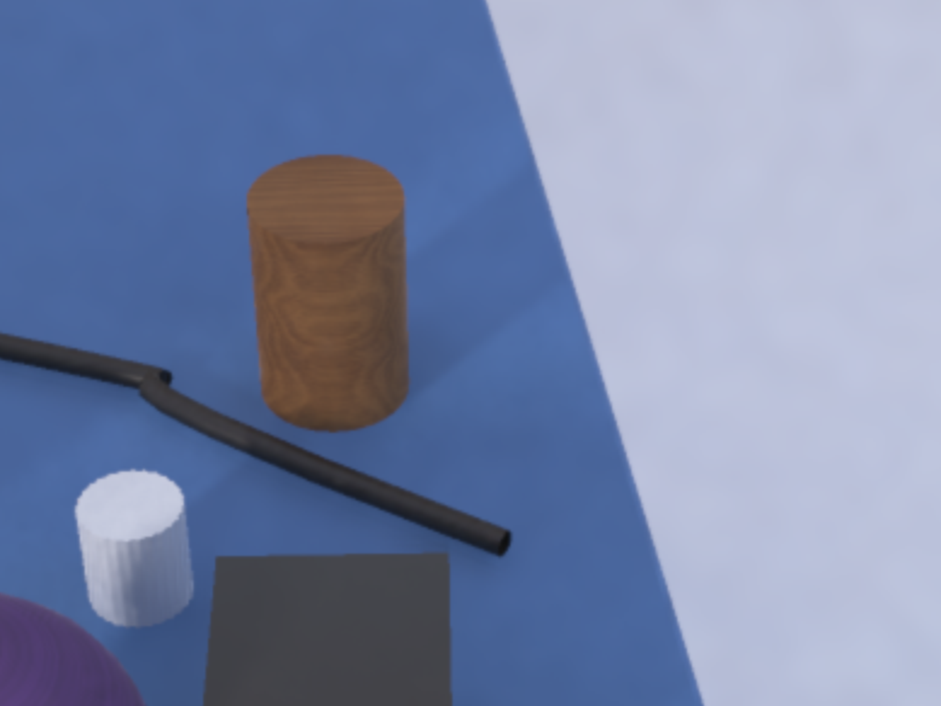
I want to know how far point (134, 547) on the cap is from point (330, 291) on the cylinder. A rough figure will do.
roughly 7cm

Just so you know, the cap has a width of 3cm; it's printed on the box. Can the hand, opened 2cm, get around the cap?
no

